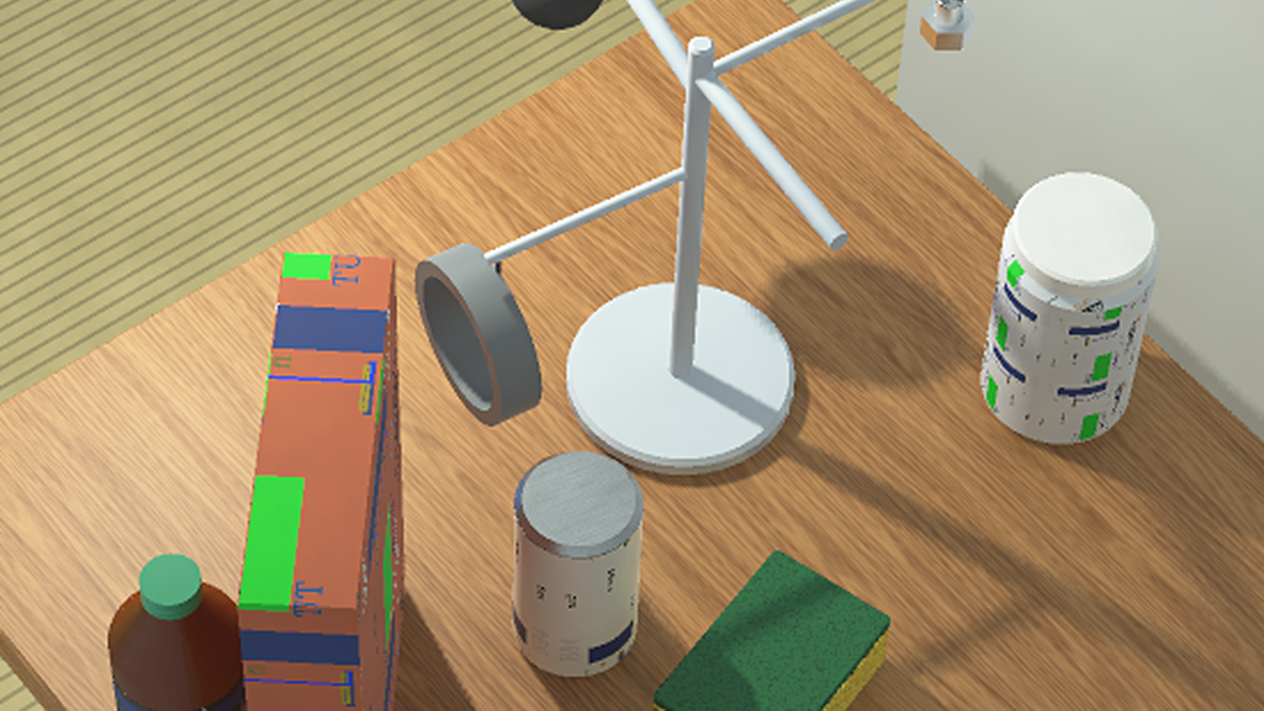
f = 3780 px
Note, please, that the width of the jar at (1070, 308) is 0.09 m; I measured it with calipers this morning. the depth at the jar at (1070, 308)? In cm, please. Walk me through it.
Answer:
Actual size ≈ 9.0 cm (from the question)
Opposite edges: (994, 292), (1142, 324)
Apparent size = √((1142 - 994)² + (324 - 292)²) = 151 px
Distance = focal length × actual size / apparent size = 3780 × 9.0 / 151 = 225.3 cm
